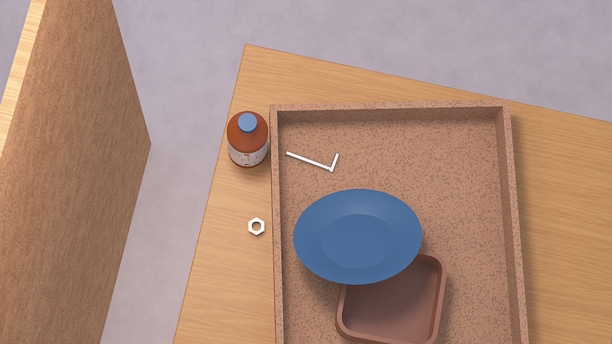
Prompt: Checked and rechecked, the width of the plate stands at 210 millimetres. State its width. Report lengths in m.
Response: 0.21 m

